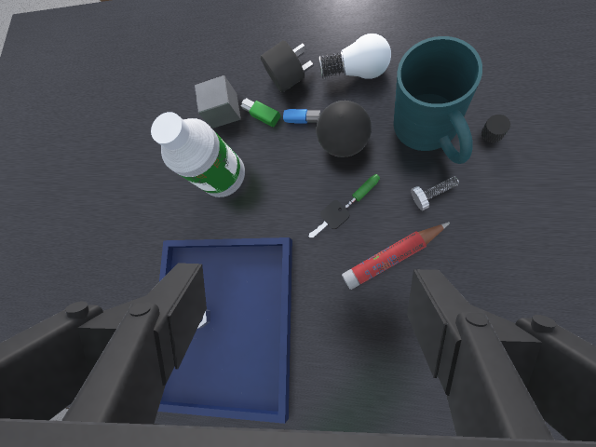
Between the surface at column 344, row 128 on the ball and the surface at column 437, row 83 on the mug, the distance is 0.113 meters.
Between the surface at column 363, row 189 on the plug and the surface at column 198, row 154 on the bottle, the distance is 0.167 meters.
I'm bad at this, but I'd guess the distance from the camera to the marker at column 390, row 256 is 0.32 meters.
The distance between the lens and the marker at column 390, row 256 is 0.336 meters.
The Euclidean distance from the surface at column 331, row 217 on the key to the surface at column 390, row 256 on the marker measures 0.074 meters.
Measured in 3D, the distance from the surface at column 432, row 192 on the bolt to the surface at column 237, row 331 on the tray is 0.243 meters.
